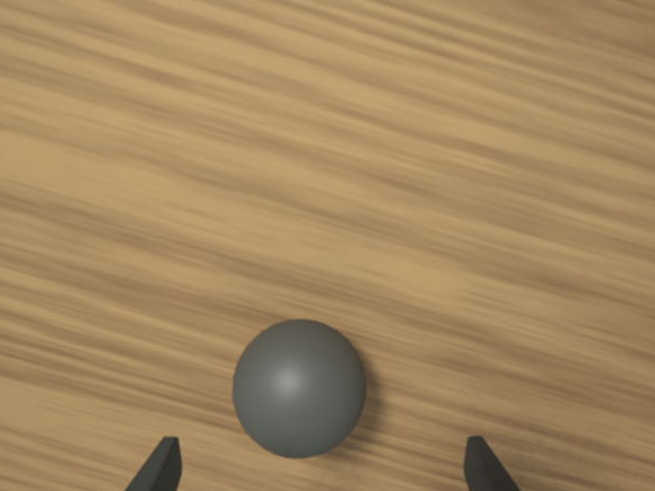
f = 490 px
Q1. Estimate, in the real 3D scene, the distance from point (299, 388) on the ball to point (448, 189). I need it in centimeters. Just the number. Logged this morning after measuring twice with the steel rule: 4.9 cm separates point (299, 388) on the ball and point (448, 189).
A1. 4.9

